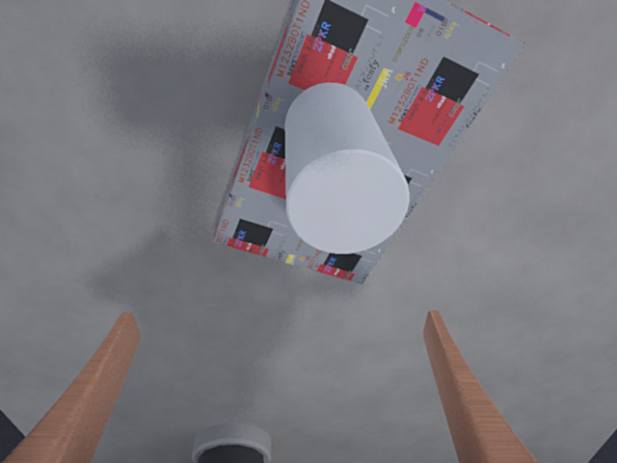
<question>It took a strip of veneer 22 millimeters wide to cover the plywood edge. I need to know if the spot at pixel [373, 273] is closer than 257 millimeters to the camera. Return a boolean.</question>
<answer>False</answer>
